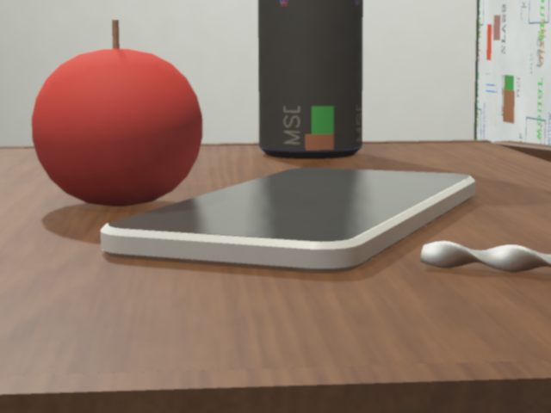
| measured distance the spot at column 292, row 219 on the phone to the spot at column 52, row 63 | 3.787 metres |
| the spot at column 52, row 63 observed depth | 3.983 metres |
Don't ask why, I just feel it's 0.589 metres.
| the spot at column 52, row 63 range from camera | 3.983 metres |
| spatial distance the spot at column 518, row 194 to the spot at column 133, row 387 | 0.266 metres |
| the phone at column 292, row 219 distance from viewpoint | 0.318 metres |
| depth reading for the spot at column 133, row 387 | 0.191 metres |
